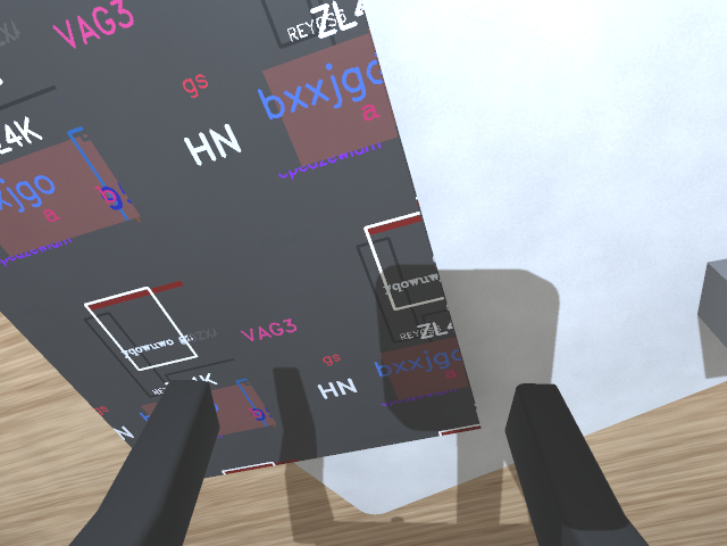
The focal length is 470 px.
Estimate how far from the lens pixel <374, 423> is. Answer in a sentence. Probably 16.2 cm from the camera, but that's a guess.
Pixel <374, 423> has a depth from the camera of 21 cm.
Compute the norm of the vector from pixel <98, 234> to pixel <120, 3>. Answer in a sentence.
Pixel <98, 234> and pixel <120, 3> are 7.3 cm apart.
